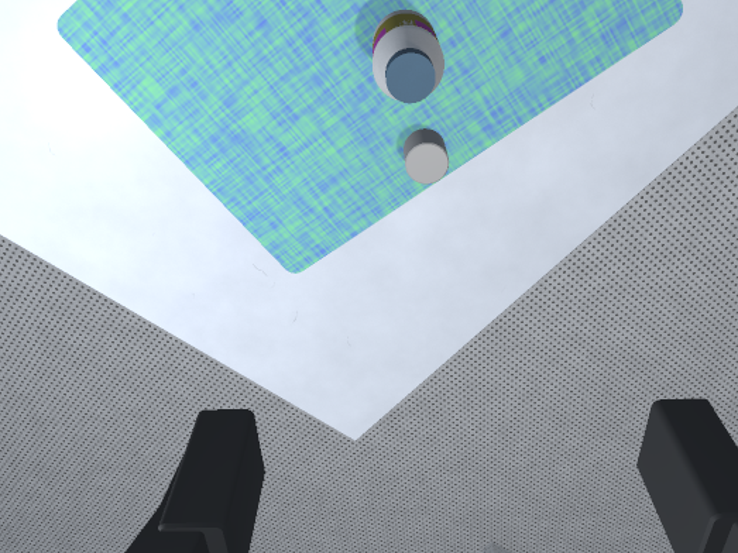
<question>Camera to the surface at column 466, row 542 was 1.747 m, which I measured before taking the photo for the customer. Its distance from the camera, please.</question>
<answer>1.747 m</answer>
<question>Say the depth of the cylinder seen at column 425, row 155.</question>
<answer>Approx. 0.4 m</answer>
